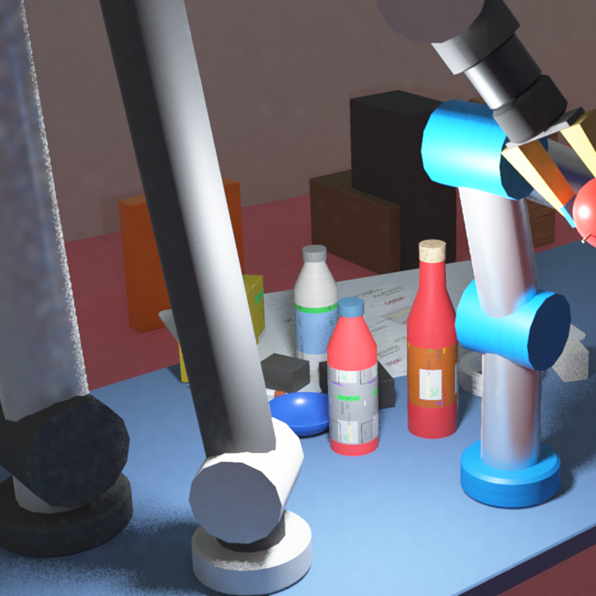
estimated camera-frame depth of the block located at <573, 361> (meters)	1.69
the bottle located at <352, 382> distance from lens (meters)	1.47
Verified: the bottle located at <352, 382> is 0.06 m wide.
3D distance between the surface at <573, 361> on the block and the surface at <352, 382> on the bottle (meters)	0.37
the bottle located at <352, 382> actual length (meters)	0.2
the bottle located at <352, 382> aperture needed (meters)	0.06
